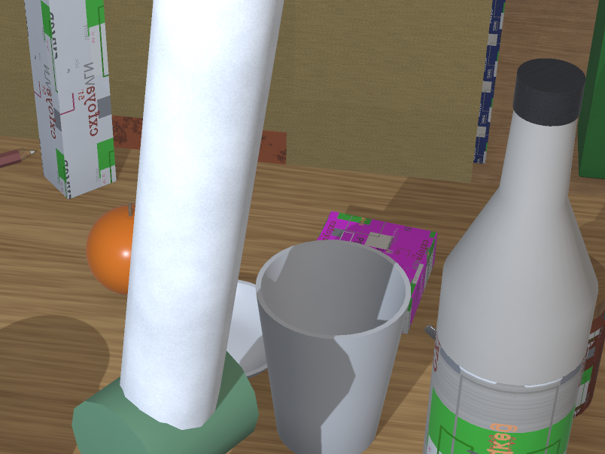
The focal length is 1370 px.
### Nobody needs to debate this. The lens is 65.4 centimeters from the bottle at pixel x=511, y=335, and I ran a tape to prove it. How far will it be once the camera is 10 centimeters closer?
55.4 centimeters

